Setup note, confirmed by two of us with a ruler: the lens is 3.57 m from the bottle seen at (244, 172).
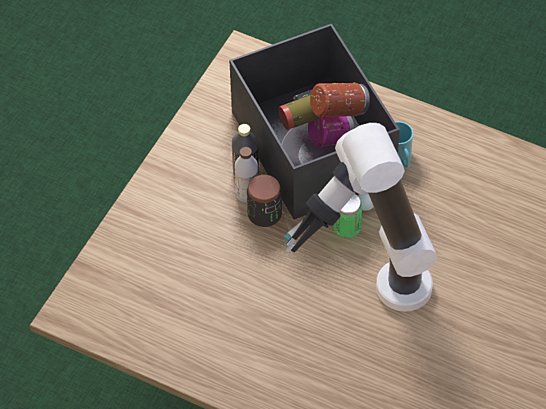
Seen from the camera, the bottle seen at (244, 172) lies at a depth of 3.57 m.
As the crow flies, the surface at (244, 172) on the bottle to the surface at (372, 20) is 1.32 m.
